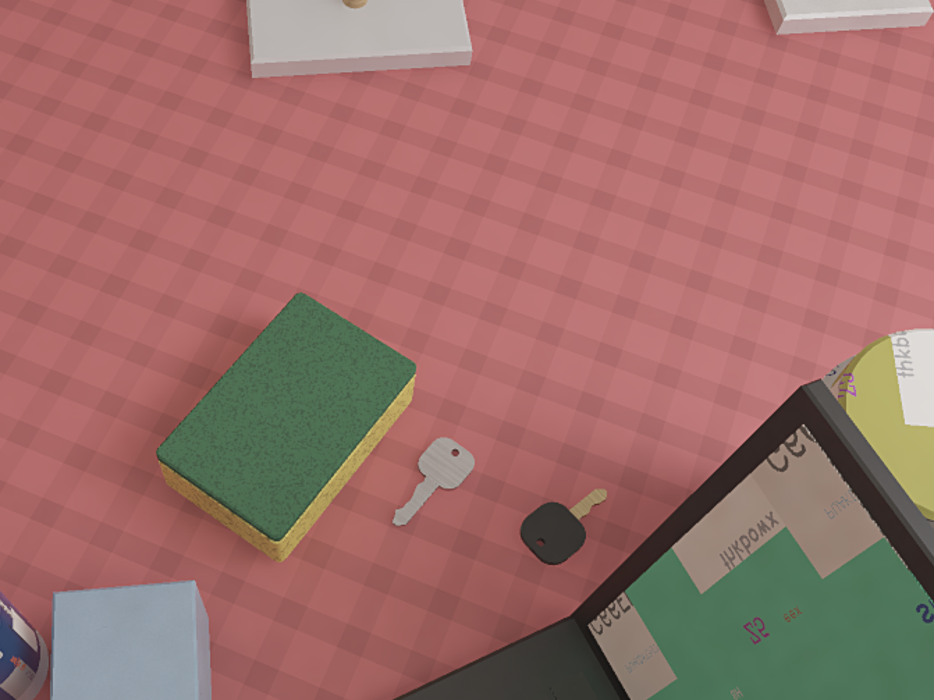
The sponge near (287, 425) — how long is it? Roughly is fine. 0.11 m
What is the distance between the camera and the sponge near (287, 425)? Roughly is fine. 0.48 m
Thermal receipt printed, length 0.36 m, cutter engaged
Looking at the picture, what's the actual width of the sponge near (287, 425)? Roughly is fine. 0.08 m
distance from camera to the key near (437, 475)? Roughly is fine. 0.51 m
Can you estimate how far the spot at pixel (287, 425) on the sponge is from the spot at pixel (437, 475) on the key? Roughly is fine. 0.08 m
